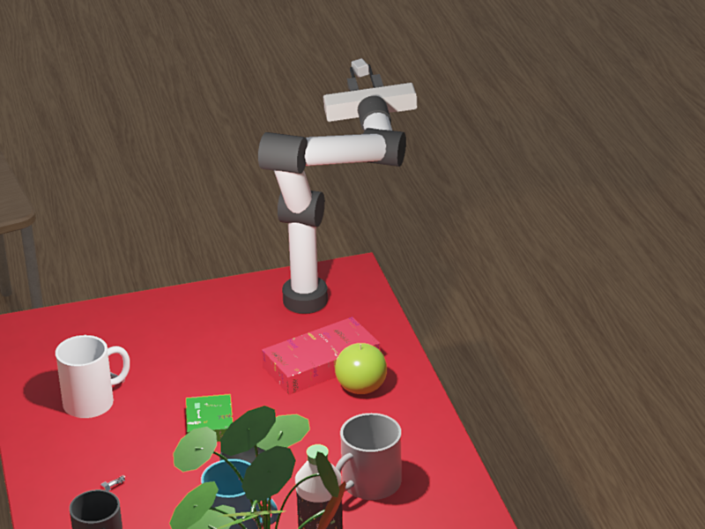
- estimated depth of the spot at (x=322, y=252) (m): 4.87
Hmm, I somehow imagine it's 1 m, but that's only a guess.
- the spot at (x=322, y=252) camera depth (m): 4.87
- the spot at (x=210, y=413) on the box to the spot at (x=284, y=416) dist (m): 0.52
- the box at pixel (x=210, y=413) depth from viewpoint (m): 2.82
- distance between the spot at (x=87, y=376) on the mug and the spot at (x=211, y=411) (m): 0.2
